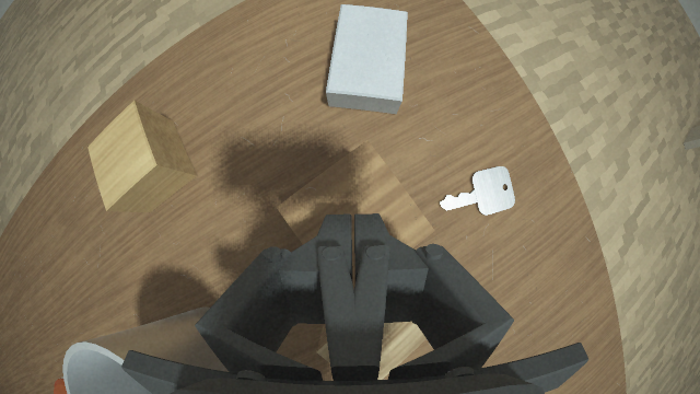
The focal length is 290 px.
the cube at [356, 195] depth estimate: 4.7 in
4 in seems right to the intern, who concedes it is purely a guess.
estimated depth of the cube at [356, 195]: 4.7 in
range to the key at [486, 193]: 6.4 in
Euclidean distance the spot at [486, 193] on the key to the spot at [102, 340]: 8 in
